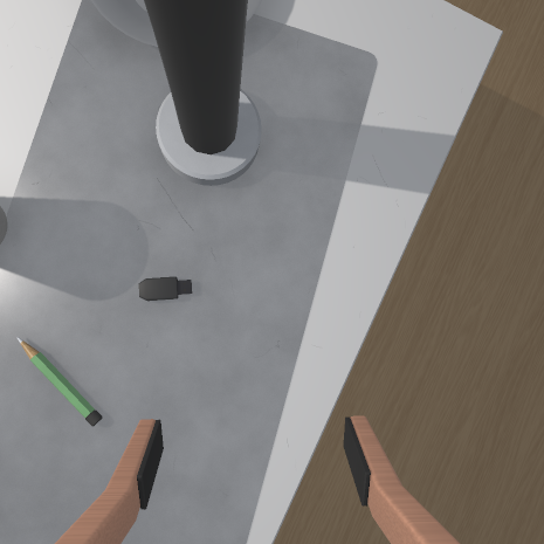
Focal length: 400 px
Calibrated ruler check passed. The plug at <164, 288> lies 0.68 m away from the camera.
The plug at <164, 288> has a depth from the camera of 0.68 m.
